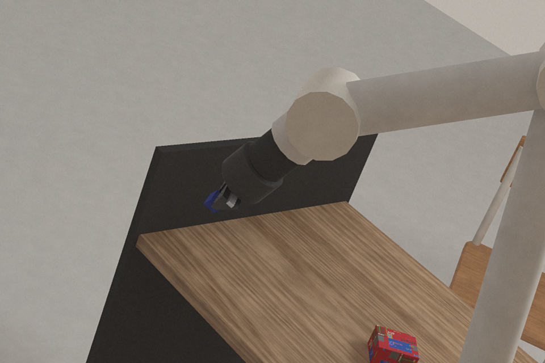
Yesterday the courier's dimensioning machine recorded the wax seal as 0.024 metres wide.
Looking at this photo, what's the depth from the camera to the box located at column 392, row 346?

~1.83 metres

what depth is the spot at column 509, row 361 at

~1.46 metres

